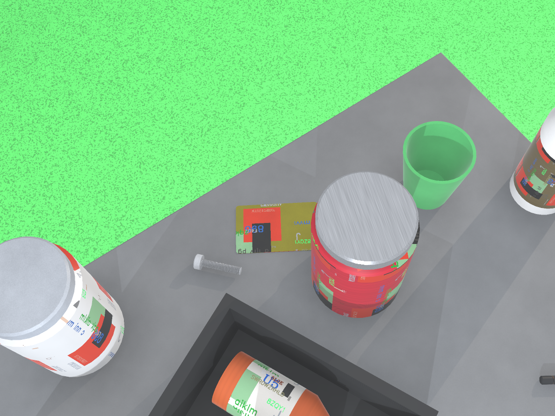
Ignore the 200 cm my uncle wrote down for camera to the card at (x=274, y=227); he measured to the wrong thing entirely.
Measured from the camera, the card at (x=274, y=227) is 66.2 cm away.
